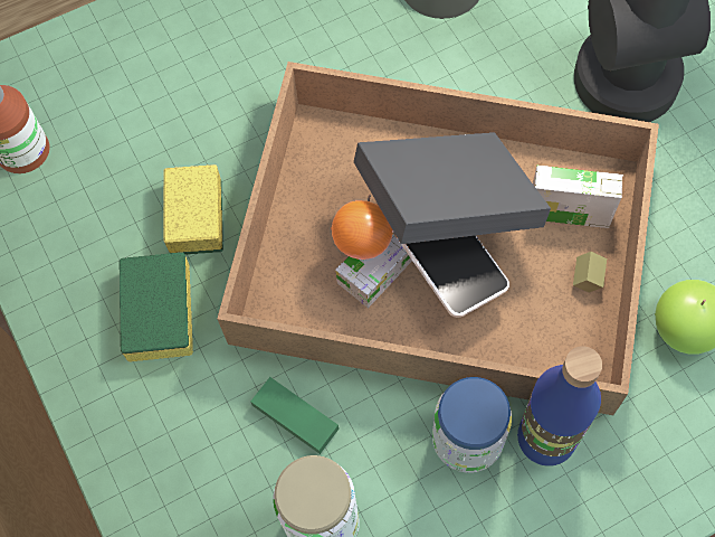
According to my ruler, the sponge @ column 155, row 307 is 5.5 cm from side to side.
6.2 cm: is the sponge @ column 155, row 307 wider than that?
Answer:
No.
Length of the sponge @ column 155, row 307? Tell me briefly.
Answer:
8.3 cm.
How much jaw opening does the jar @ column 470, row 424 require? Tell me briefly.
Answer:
5.3 cm
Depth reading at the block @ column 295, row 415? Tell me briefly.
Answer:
That's 84.5 cm.
